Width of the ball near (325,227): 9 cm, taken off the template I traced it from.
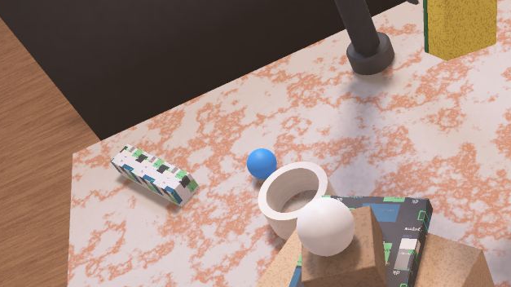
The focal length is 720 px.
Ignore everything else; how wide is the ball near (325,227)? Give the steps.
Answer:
True size ≈ 9.0 cm (from the question)
There's nothing to calculate: the width is 9.0 cm.
